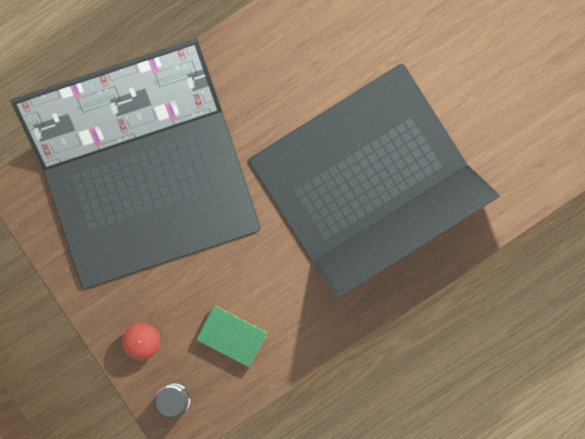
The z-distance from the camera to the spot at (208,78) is 4.1 meters.
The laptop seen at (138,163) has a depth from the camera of 4.2 meters.
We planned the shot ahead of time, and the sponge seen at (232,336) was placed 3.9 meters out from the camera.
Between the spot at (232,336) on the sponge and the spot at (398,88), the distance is 0.5 meters.
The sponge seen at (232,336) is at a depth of 3.9 meters.
